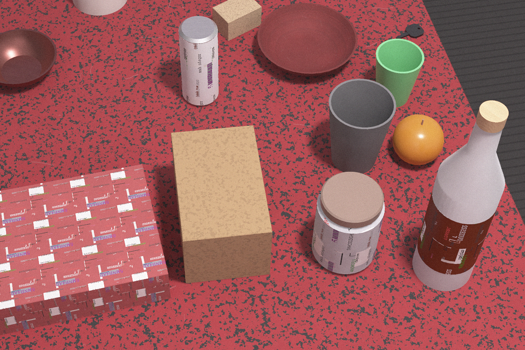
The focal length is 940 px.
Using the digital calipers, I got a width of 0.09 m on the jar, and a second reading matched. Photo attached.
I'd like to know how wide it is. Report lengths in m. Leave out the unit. 0.09
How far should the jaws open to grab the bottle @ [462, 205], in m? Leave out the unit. 0.08
